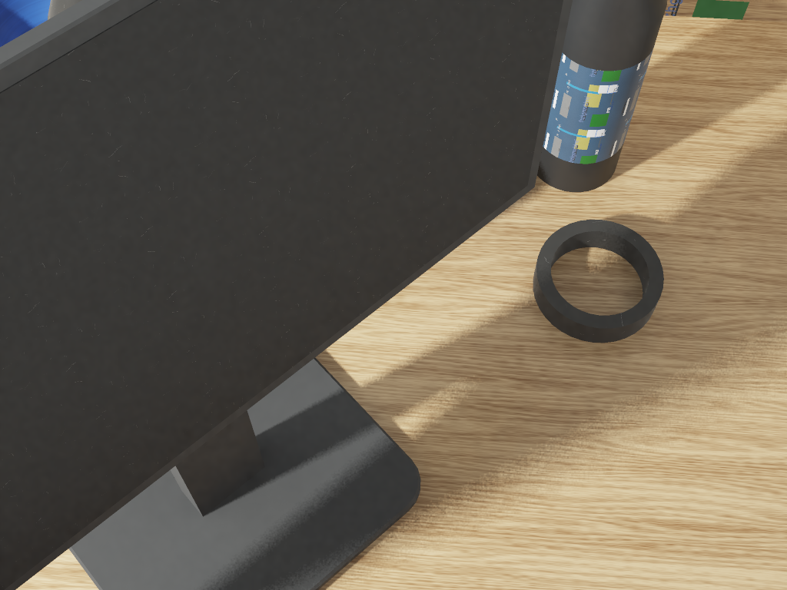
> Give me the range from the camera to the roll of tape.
~82.4 centimetres.
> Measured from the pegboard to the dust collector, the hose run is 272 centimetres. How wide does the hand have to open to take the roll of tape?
~9.7 centimetres.
